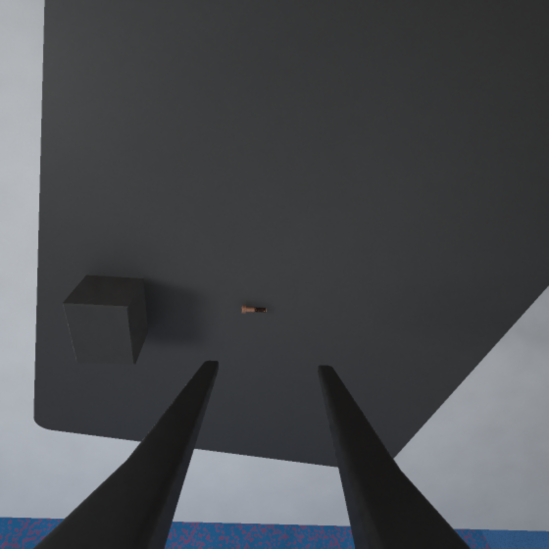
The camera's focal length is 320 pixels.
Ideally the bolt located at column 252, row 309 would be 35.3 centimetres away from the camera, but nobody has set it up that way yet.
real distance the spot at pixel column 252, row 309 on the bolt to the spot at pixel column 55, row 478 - 29.2 centimetres
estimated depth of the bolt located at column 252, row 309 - 23.2 centimetres
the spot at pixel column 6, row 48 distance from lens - 15.2 centimetres
